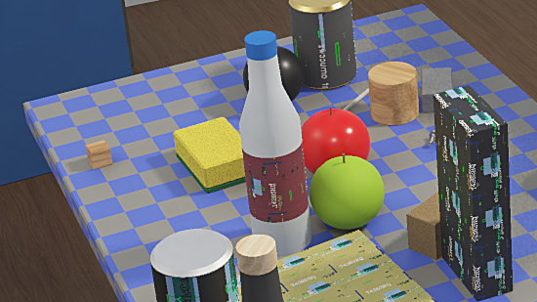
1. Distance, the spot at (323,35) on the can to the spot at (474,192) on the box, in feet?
1.5 ft
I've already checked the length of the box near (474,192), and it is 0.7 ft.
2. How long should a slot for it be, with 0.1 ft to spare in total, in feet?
0.8 ft
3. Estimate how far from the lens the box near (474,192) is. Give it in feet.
5 ft
